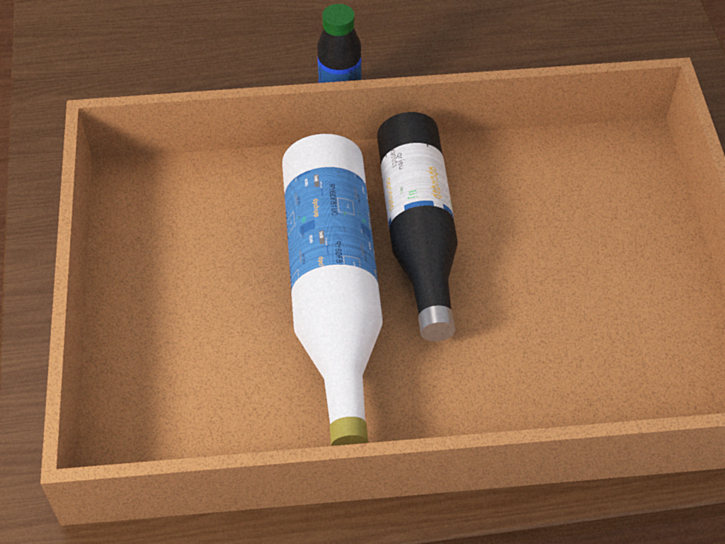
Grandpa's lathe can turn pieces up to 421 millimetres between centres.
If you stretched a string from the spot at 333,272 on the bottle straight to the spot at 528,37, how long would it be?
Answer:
Roughly 427 millimetres
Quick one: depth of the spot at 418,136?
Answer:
Roughly 1146 millimetres
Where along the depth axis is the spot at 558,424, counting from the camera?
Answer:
Roughly 1033 millimetres
